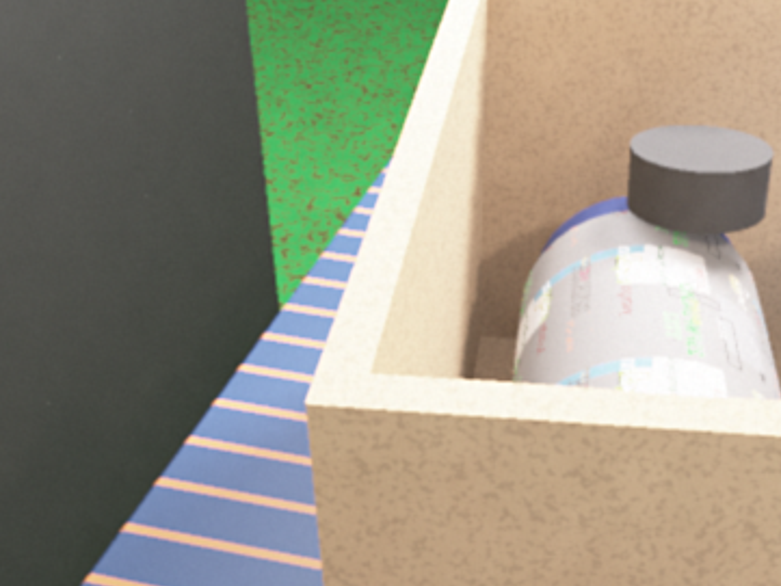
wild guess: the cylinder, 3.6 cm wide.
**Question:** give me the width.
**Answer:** The cylinder measures 4.6 cm across.

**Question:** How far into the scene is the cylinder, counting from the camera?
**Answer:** Measured from the camera, the cylinder is 34.3 cm away.

